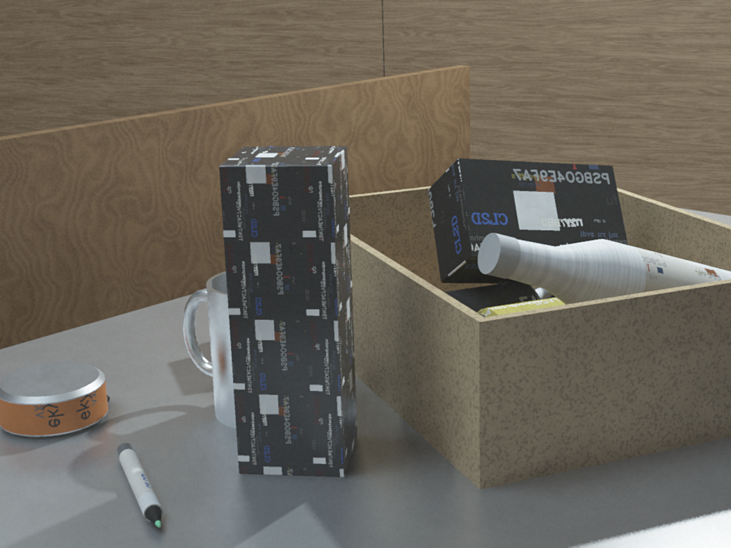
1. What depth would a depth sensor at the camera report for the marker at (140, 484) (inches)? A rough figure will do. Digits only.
32
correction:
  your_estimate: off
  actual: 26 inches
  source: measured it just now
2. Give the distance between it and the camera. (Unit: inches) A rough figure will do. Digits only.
26
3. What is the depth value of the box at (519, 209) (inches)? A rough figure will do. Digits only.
33
